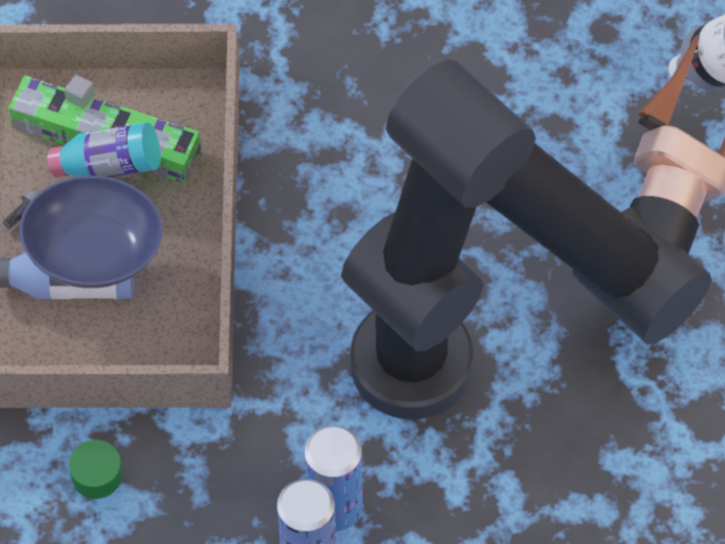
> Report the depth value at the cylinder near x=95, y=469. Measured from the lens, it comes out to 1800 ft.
I think there's been a mix-up: it looks like 11 ft, not 1800 ft.
